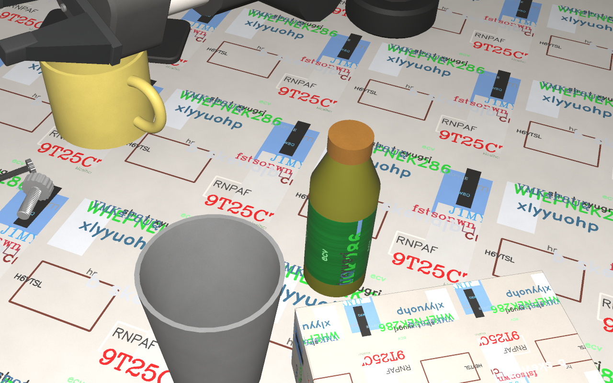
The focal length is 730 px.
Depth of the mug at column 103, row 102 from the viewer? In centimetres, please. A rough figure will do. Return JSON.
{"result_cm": 62}
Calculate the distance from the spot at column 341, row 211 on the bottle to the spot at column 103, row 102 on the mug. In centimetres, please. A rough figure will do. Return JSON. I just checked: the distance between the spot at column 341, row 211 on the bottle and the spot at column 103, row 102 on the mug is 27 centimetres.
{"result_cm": 27}
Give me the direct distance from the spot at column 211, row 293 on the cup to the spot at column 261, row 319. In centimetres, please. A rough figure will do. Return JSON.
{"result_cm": 10}
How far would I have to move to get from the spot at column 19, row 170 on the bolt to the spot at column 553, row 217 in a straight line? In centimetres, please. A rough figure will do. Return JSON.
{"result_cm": 49}
